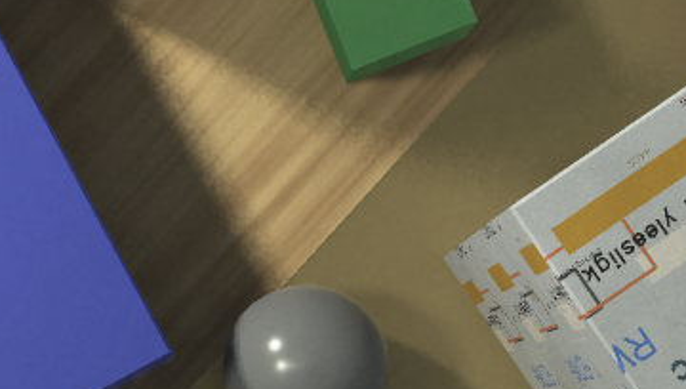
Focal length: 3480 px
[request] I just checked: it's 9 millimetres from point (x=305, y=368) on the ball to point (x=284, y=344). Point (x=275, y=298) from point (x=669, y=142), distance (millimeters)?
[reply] About 198 millimetres
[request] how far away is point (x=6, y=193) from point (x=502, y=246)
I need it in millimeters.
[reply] About 153 millimetres
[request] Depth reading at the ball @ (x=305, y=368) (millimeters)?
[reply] About 943 millimetres
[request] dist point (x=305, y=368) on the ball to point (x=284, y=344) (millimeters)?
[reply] 9 millimetres
